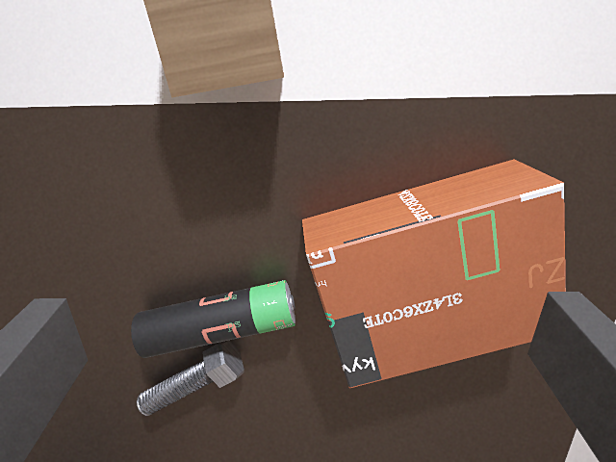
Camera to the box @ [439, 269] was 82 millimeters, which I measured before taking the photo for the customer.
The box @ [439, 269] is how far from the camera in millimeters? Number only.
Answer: 82
